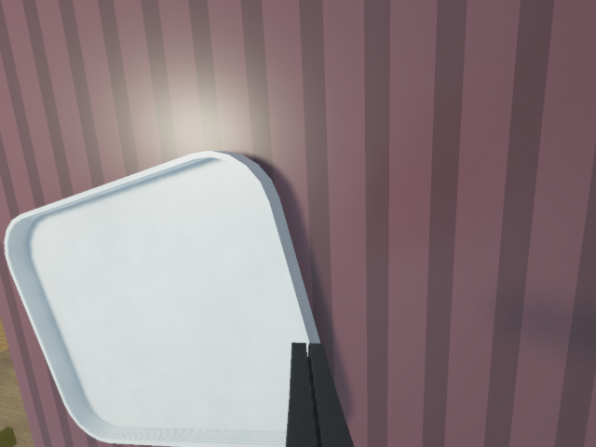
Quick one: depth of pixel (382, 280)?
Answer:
9 inches
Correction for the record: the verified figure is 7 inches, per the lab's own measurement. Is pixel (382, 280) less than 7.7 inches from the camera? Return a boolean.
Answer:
true
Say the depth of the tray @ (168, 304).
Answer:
9 inches
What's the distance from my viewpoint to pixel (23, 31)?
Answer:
8.6 inches
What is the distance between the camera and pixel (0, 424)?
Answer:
59.1 inches
